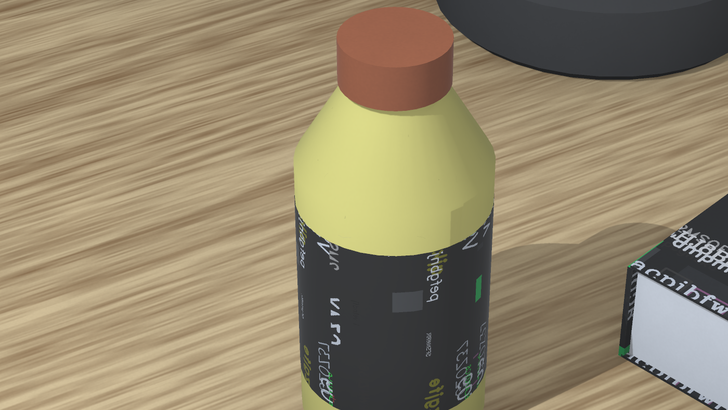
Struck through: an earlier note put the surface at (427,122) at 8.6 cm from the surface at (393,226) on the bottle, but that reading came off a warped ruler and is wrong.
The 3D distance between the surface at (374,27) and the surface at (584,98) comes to 21.4 cm.
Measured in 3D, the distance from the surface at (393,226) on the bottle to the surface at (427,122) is 2.8 cm.
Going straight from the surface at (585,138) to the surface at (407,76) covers 20.4 cm.
